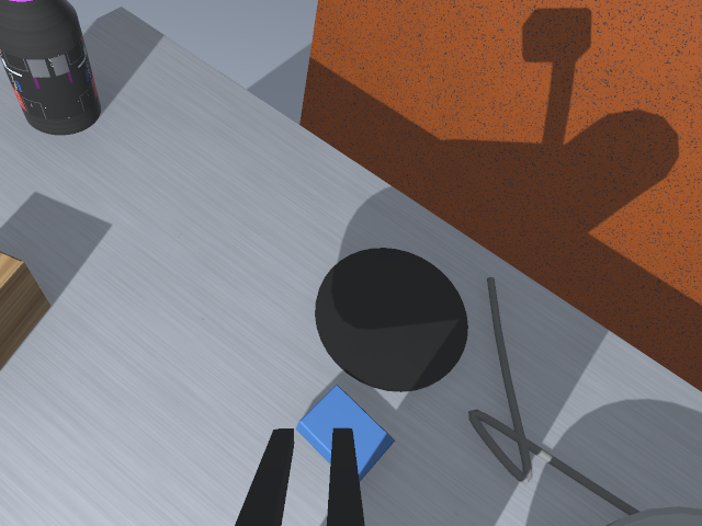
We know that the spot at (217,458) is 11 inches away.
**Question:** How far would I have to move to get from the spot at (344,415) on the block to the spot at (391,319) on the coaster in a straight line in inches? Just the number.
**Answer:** 2.9

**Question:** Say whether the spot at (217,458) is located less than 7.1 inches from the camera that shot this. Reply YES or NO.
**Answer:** NO.

